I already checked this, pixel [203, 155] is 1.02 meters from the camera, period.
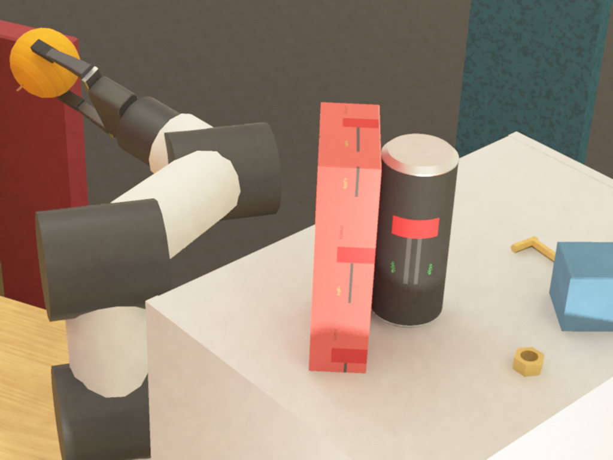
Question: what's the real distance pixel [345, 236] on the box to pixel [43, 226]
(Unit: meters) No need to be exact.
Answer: 0.31 meters

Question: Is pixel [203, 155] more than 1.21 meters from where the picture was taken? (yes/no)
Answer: no

